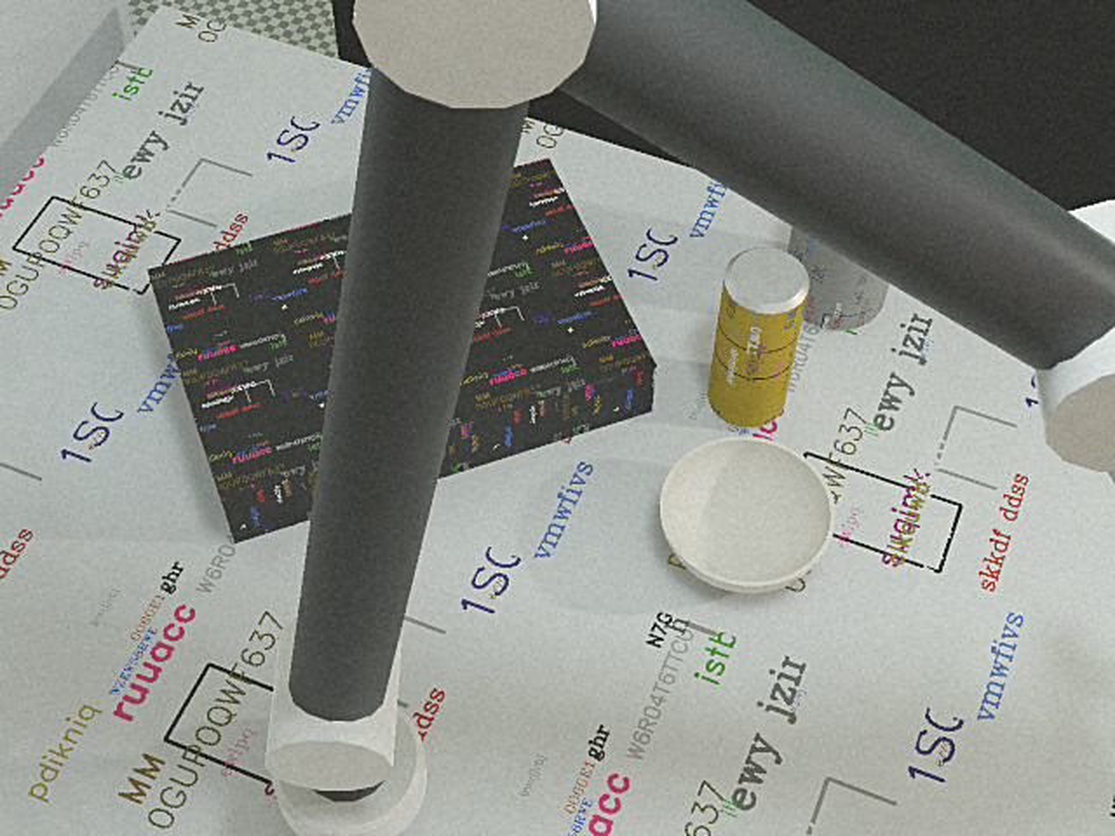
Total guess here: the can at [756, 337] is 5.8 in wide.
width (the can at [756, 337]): 2 in
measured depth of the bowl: 44.3 in
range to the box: 45 in
